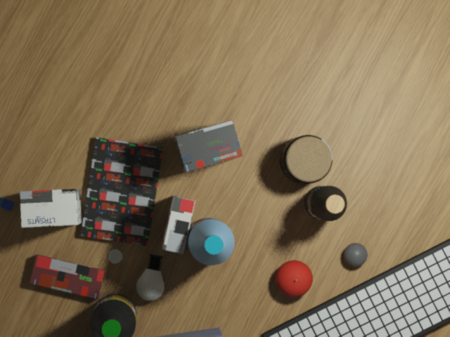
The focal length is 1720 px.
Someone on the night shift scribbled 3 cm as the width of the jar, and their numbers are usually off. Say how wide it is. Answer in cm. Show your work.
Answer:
Depth ≈ 292.6 cm
Endpoints: (279, 159), (332, 159)
Size in the image = 332 - 279 = 53 px
Physical size = depth × size in the image / focal length = 292.6 × 53 / 1720 = 9.0 cm
